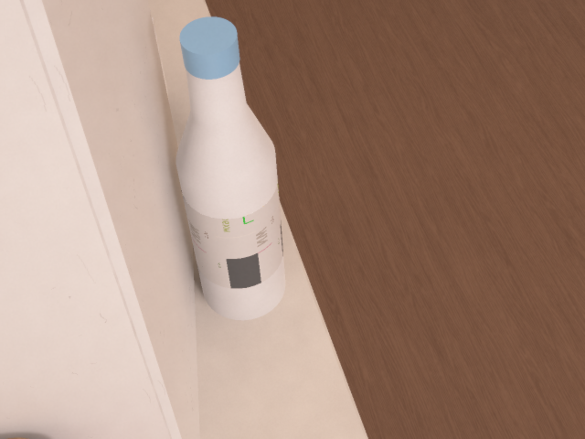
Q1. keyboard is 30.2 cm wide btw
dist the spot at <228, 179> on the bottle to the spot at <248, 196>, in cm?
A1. 1.8 cm.

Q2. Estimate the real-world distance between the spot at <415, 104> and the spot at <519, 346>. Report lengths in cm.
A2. 57.3 cm.

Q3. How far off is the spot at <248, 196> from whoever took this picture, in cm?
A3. 52.3 cm.

